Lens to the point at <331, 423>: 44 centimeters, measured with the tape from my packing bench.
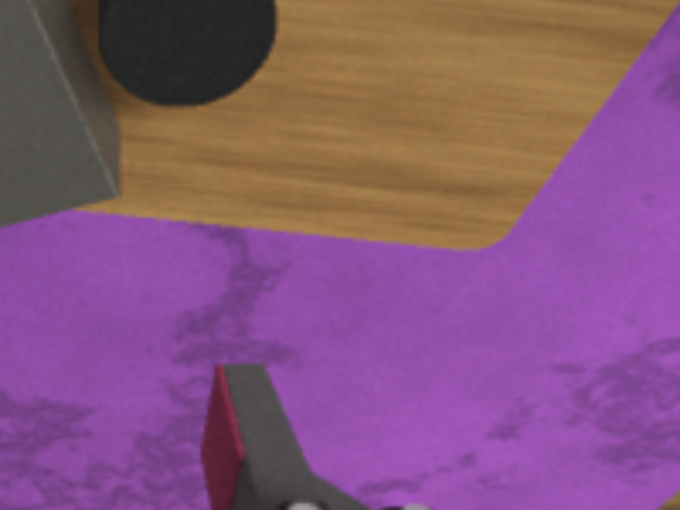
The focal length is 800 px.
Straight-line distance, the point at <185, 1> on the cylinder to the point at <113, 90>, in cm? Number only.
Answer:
6
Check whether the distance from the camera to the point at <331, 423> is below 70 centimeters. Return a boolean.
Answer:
True
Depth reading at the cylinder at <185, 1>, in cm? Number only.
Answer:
21
